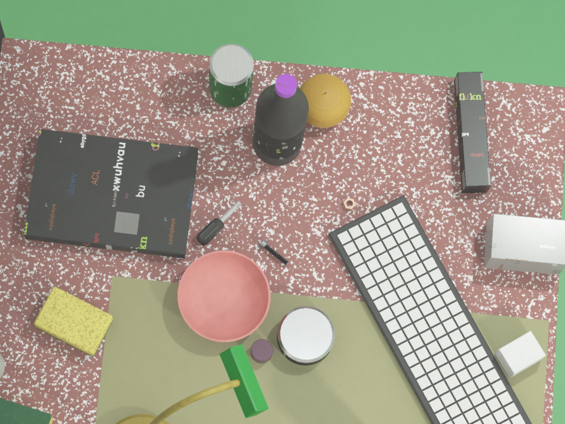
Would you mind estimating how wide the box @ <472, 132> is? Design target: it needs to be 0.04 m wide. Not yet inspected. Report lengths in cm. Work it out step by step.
Distance ≈ 296.4 cm
Opposite edges: (457, 133), (486, 131)
Size in pixels = √((486 − 457)² + (133 − 131)²) = 29 px
Focal length ≈ 1960 px
Physical size = distance × size in pixels / focal length = 296.4 × 29 / 1960 = 4.4 cm
